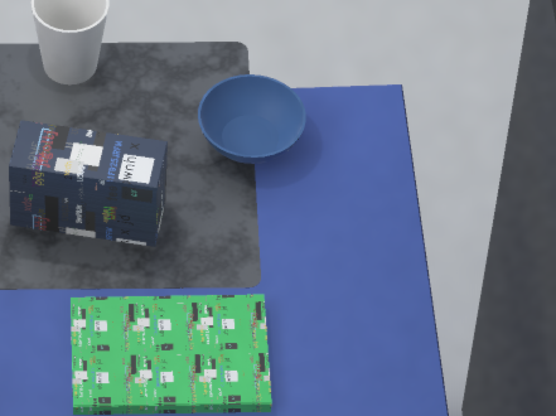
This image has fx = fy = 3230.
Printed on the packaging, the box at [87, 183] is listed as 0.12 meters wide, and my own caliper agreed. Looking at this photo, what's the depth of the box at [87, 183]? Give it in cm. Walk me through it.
Actual span = 12.0 cm (your figure)
Endpoints: (9, 171), (164, 194)
Span in pixels = sqrt((164 - 9)^2 + (194 - 171)^2) = 157 px
Depth = focal length * actual span / span in pixels = 3230 * 12.0 / 157 = 246.9 cm
